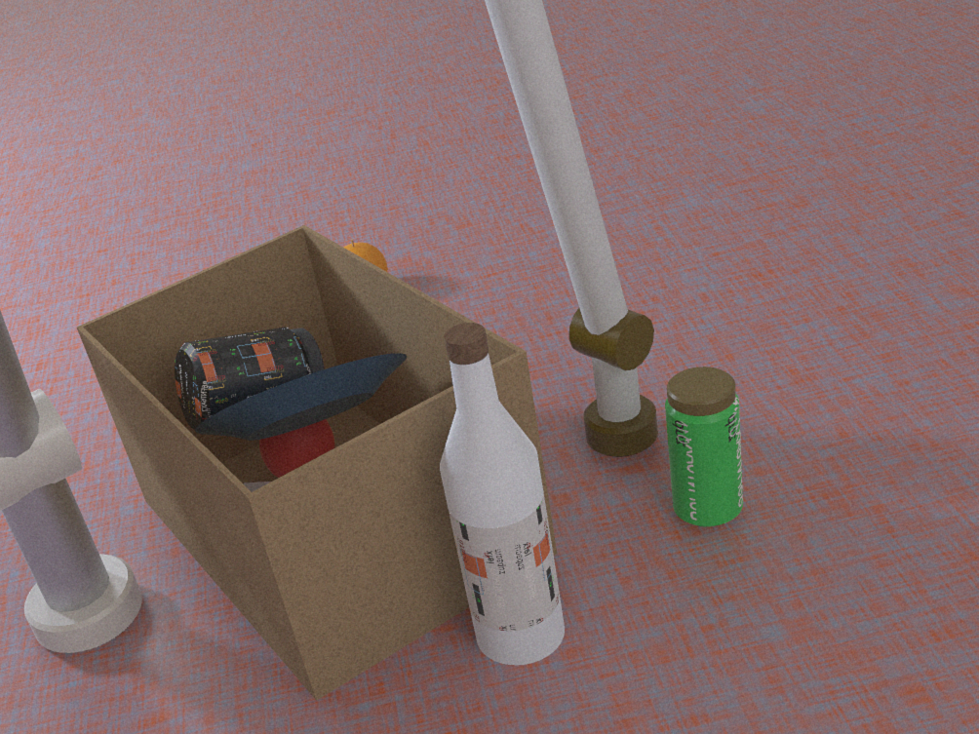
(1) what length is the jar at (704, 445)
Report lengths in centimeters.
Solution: About 14.6 cm, I think.
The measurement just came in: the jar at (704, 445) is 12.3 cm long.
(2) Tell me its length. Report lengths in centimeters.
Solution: Using the given value, 12.3 cm.
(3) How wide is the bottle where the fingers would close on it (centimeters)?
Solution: 6.1 cm
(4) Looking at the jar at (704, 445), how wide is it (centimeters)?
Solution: 5 cm wide.
